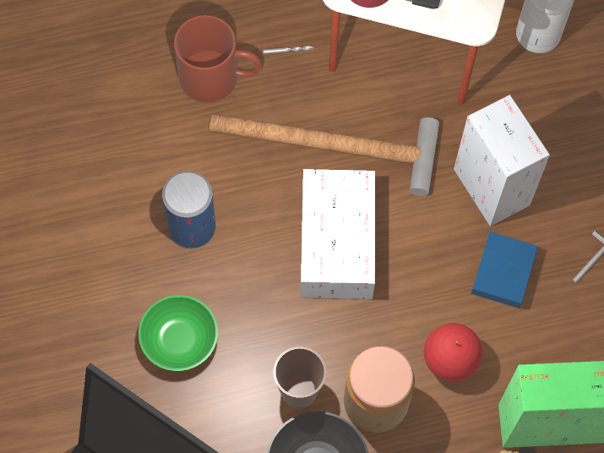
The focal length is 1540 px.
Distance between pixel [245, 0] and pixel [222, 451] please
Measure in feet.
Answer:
2.2 feet
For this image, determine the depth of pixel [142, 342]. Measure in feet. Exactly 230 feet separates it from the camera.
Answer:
It looks closer to 6.7 feet, so I'd double-check that 230 feet.
